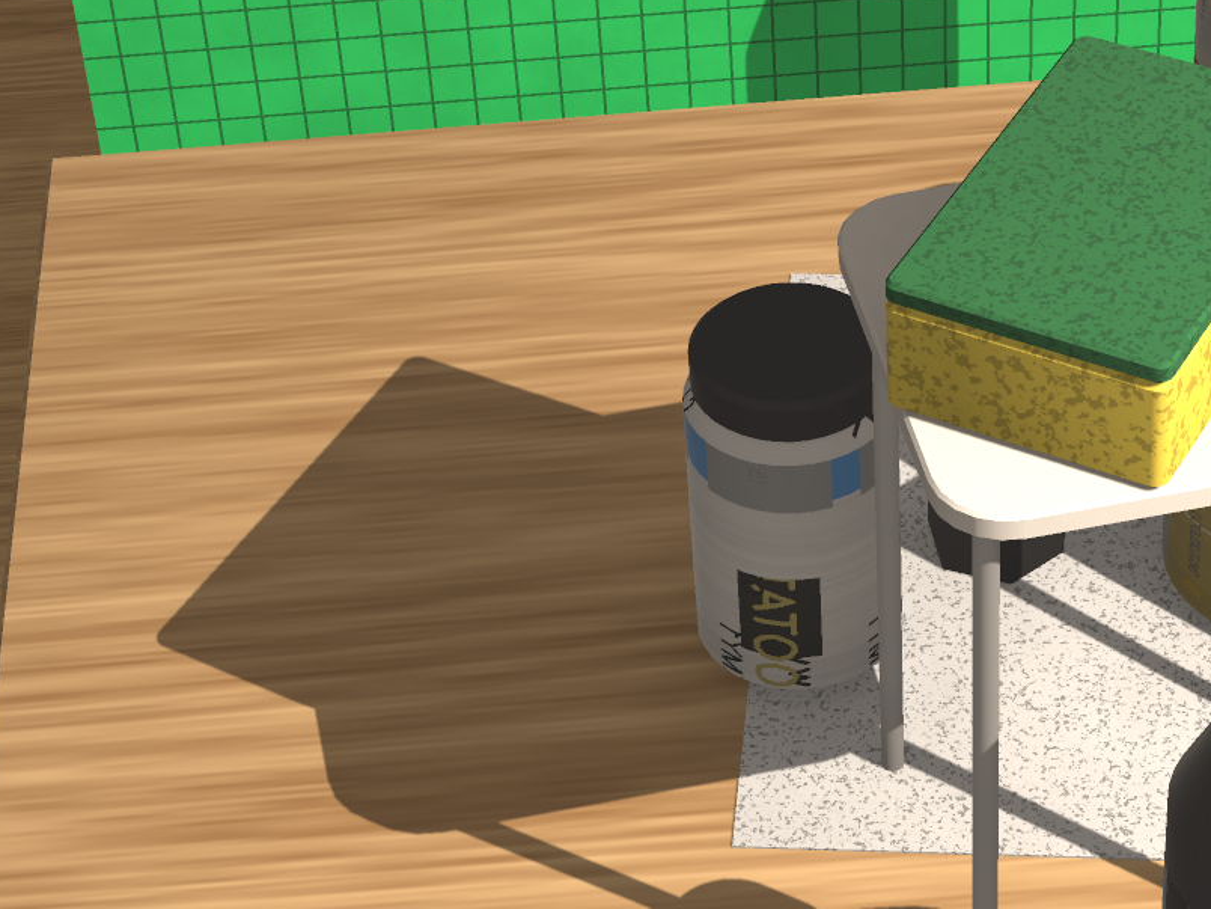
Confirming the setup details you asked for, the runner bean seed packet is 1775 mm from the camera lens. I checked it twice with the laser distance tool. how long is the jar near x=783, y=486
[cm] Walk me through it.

Distance from the camera ≈ 110.7 cm
Edge pixels: (775, 284), (784, 688)
Size in pixels = sqrt((784 - 775)^2 + (688 - 284)^2) = 404 px
Focal length ≈ 3770 px
True size = distance from the camera * size in pixels / focal length = 110.7 * 404 / 3770 = 11.9 cm
